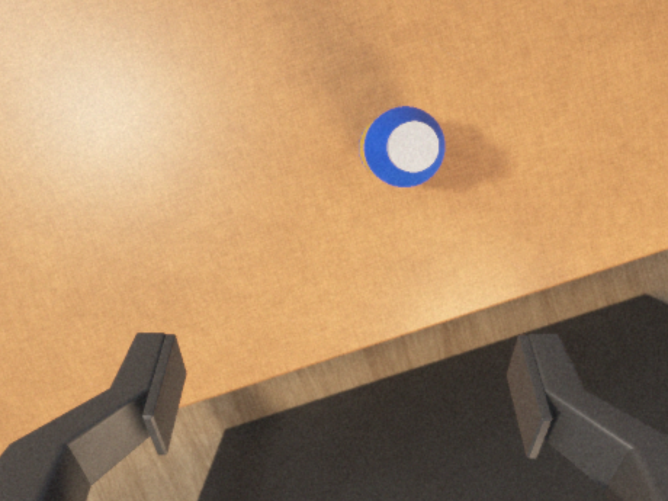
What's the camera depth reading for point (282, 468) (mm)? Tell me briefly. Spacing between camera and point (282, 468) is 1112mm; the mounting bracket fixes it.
Depth: 1112mm.

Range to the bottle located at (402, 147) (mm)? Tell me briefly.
355mm from the camera.

